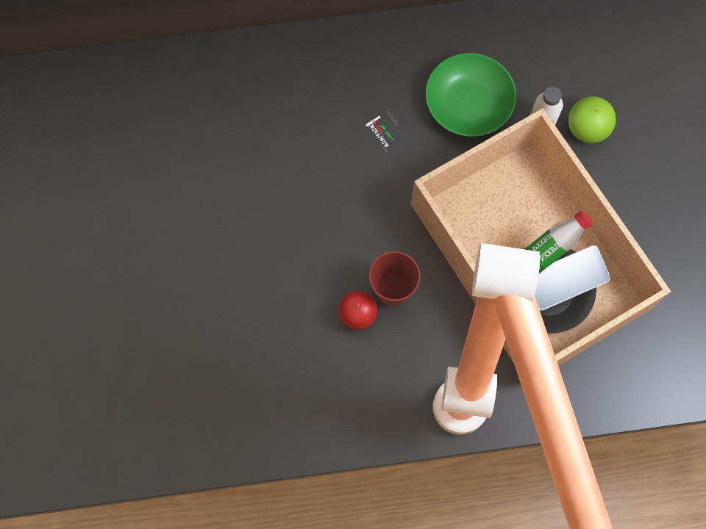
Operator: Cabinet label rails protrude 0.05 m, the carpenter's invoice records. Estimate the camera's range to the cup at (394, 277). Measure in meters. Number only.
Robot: 1.97
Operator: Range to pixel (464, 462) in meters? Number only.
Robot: 2.71
